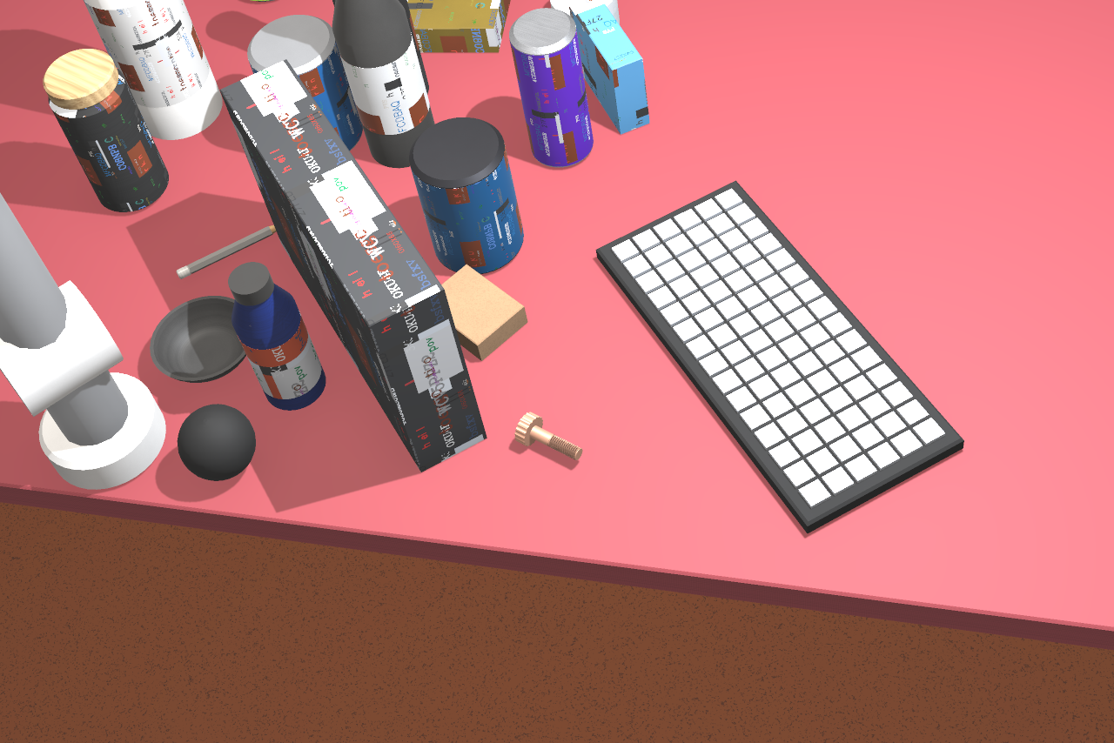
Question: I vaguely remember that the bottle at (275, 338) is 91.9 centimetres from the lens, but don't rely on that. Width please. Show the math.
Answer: Depth ≈ 116.9 cm
Edges: (244, 349), (303, 322)
Apparent span = √((303 − 244)² + (349 − 322)²) = 65 px
Focal length ≈ 1600 px
Actual span = depth × apparent span / focal length = 116.9 × 65 / 1600 = 4.7 cm
